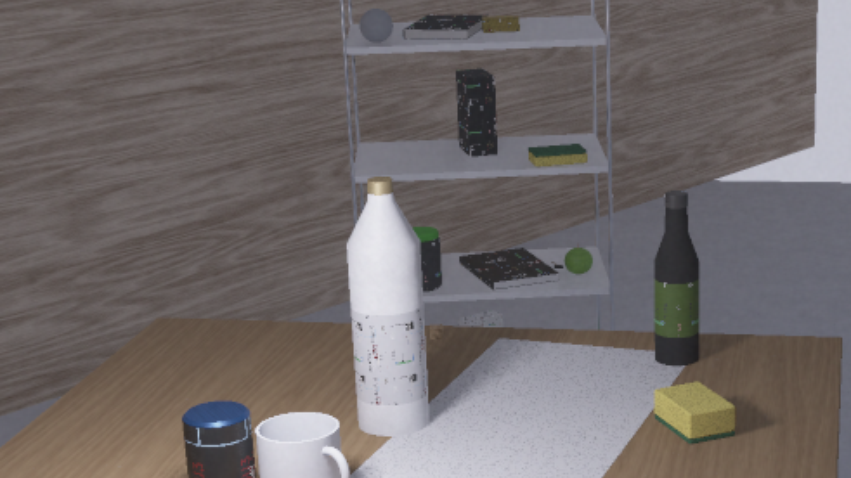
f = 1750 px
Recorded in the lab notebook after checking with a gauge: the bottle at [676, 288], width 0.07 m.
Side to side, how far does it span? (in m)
0.07
